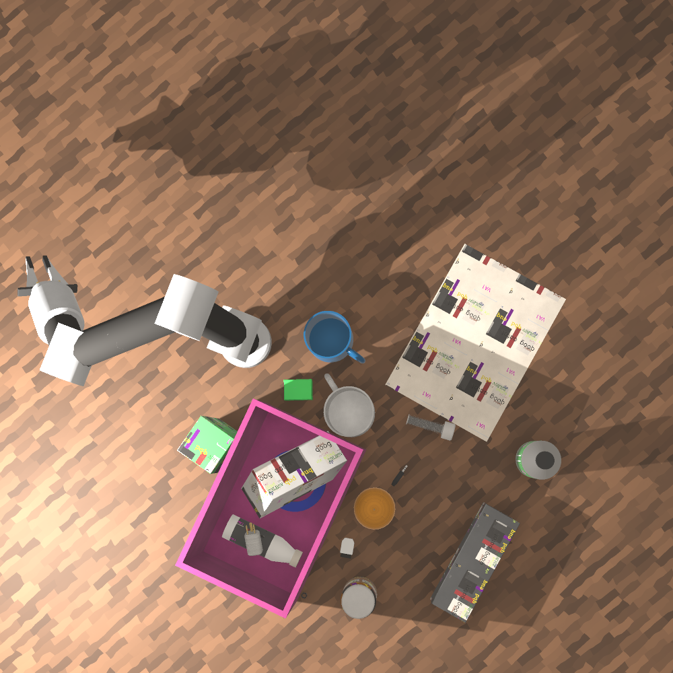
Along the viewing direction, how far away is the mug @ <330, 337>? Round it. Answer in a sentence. The distance from the camera to the mug @ <330, 337> is 7 ft.
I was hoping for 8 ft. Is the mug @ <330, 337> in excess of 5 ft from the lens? yes
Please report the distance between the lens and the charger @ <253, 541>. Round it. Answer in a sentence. The charger @ <253, 541> sits 7 ft from the camera.
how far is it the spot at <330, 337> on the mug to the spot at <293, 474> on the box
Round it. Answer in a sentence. The segment joining the spot at <330, 337> on the mug and the spot at <293, 474> on the box has a length of 1 ft.
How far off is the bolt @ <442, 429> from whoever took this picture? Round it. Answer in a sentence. Seen from the camera, the bolt @ <442, 429> lies at a depth of 7 ft.
